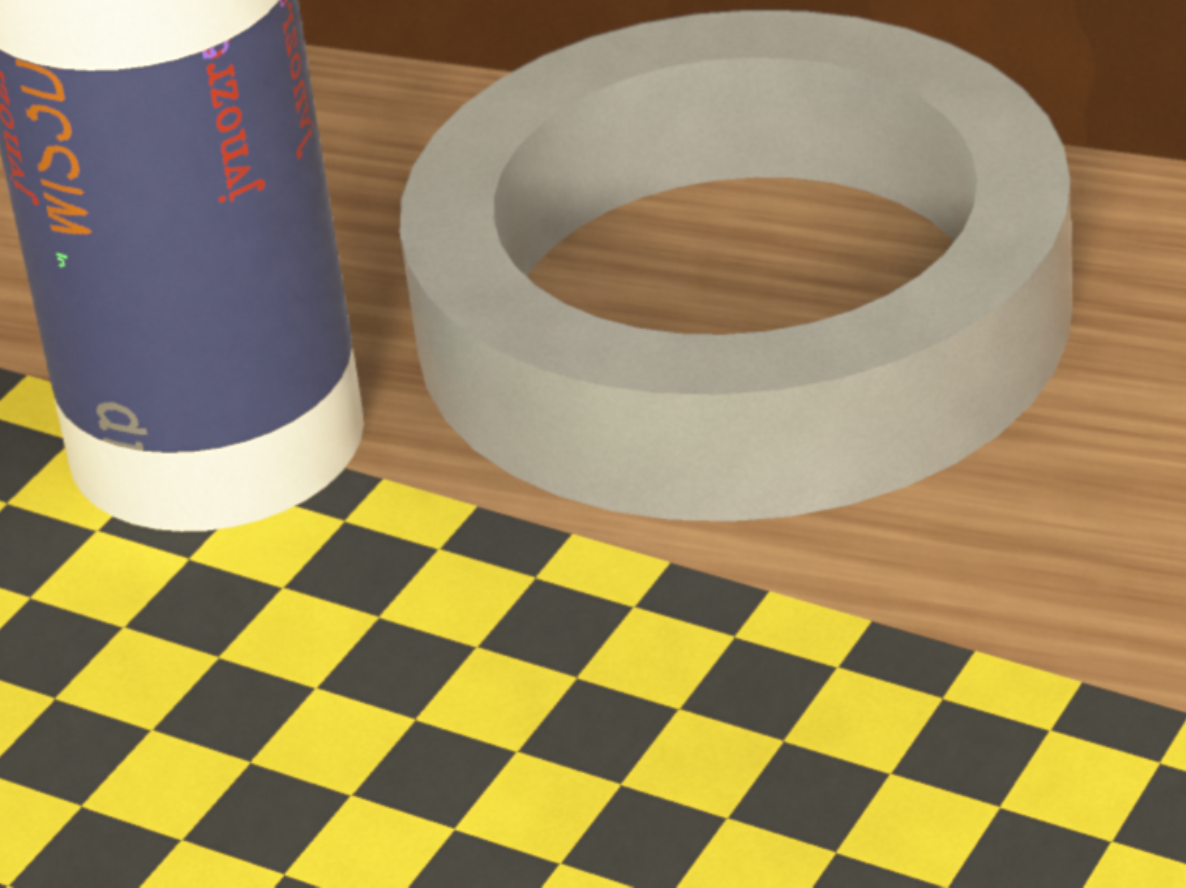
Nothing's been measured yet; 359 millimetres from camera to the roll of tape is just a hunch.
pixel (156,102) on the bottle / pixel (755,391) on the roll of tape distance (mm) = 95
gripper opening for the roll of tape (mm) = 102
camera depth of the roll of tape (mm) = 561
